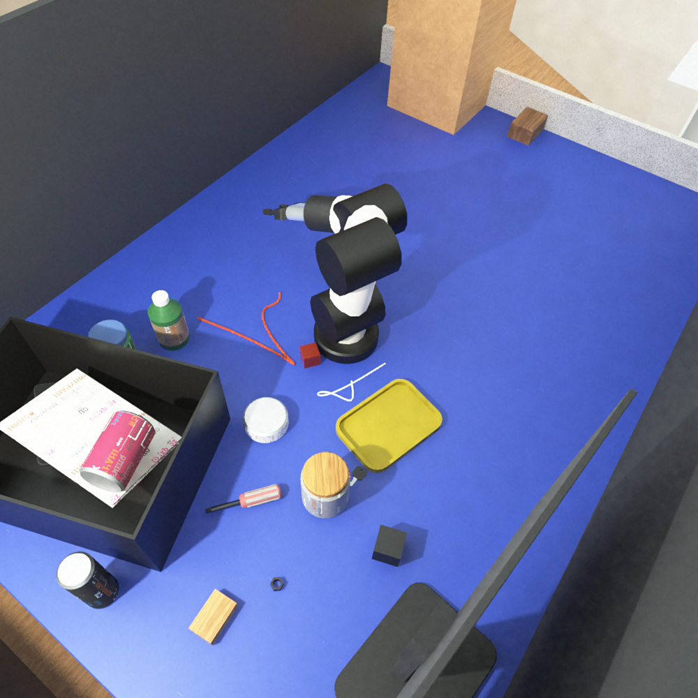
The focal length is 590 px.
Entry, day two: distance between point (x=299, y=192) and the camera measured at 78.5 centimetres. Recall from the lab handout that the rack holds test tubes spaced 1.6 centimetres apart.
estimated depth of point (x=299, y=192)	78.5 centimetres
